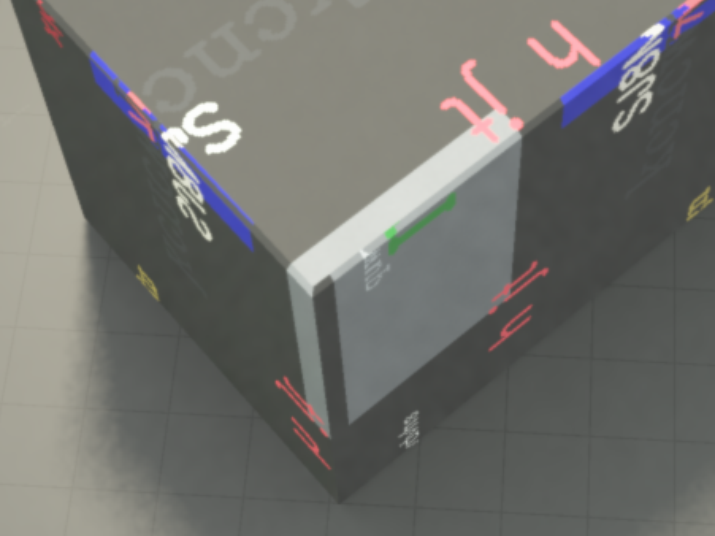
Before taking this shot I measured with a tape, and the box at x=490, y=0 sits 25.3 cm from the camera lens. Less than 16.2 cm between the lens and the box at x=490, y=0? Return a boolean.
False

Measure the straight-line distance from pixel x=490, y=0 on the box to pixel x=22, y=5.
6.4 cm.

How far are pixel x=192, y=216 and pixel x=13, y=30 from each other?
9.8 cm.

